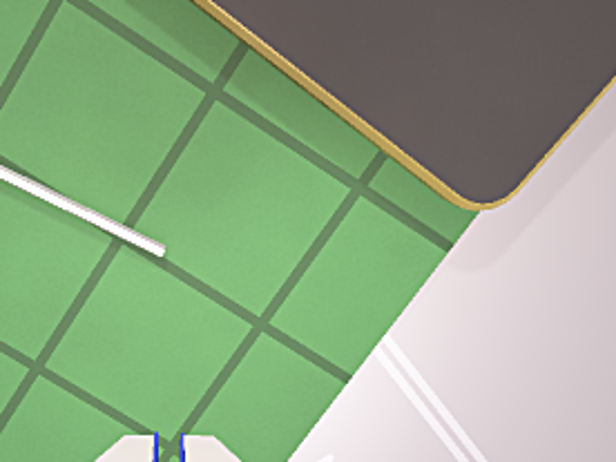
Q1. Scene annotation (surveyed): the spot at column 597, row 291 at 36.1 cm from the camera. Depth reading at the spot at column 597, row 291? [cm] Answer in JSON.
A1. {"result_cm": 36.1}

